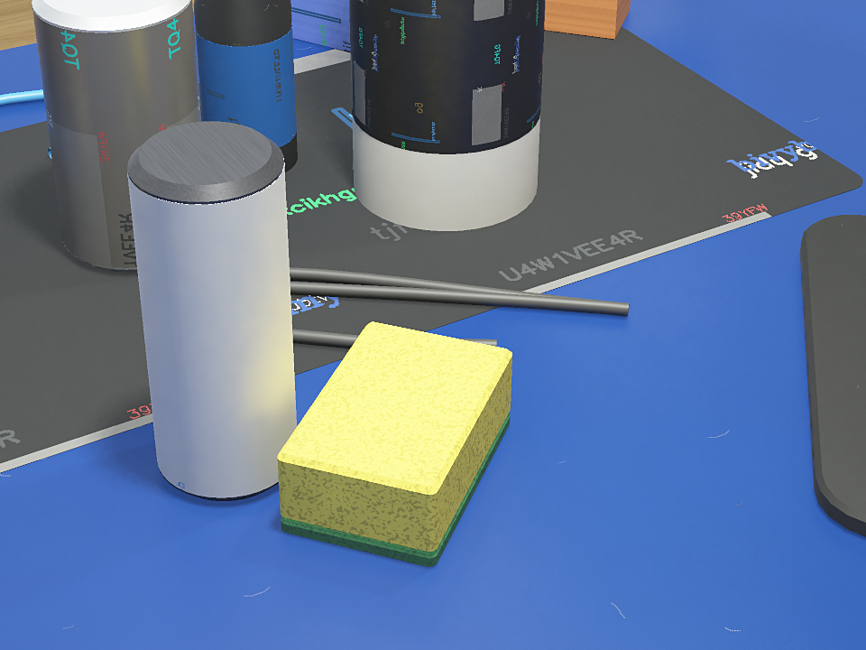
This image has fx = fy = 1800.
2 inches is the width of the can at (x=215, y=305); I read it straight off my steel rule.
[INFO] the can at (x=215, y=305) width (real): 2 inches
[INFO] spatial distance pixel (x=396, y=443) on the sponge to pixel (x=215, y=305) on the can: 3.2 inches
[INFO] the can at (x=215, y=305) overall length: 5.4 inches
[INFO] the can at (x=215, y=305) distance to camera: 23.8 inches
